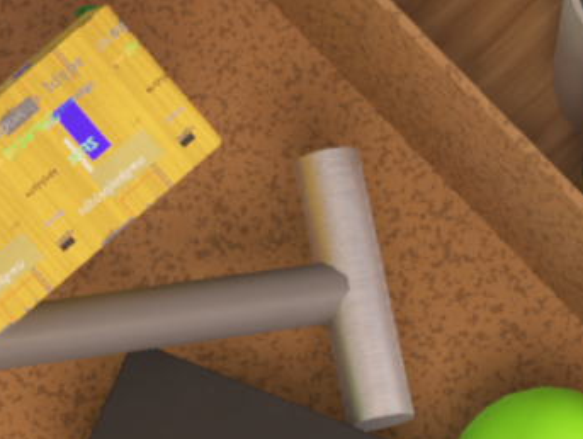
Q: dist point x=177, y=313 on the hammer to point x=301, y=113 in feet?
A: Around 0.5 ft
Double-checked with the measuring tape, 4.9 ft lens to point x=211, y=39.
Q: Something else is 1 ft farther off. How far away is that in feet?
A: 5.9 ft
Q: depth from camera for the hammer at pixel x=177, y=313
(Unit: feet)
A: Around 4.4 ft
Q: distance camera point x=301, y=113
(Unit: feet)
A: Around 4.9 ft
